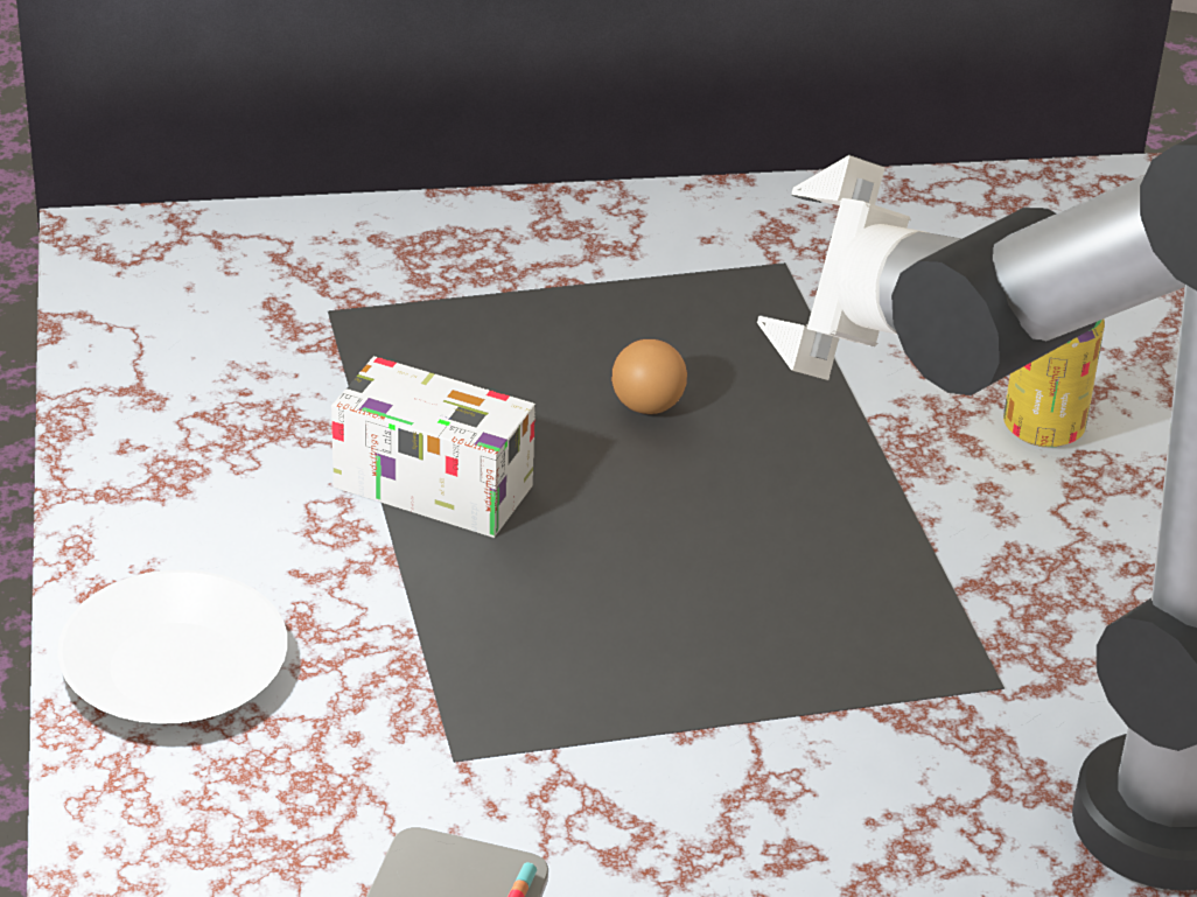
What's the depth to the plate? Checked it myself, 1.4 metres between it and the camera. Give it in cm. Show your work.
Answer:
Distance = 140.0 cm (given)
No estimate is needed, so the answer is 140.0 cm.
